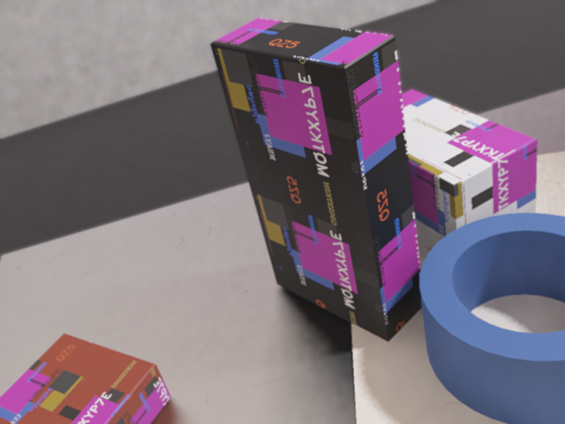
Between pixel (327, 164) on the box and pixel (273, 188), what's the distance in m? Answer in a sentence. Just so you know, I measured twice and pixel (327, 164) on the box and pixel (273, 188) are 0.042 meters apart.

It comes to 0.042 meters.

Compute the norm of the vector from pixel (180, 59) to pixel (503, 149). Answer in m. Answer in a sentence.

I get 1.941 meters.

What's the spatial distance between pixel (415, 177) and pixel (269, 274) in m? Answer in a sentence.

It comes to 0.091 meters.

